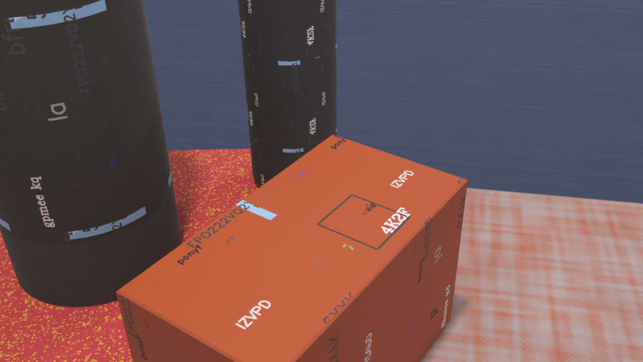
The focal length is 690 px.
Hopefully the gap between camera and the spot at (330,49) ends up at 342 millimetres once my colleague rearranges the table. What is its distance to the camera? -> 372 millimetres
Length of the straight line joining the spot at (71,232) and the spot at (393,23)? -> 492 millimetres
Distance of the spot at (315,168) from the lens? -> 291 millimetres
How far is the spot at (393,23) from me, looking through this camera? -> 726 millimetres
